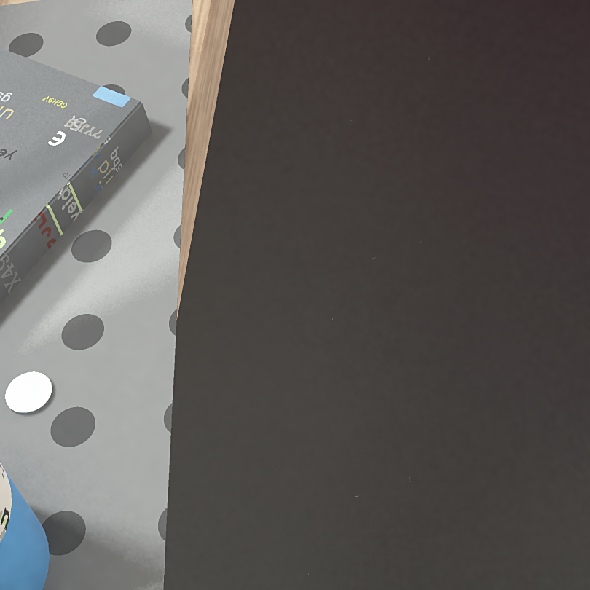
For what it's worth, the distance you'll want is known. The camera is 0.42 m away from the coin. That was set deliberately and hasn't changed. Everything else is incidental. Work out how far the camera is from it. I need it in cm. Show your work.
Distance from the camera = 42.0 cm (from the question)
There's nothing to calculate: the depth is 42.0 cm.
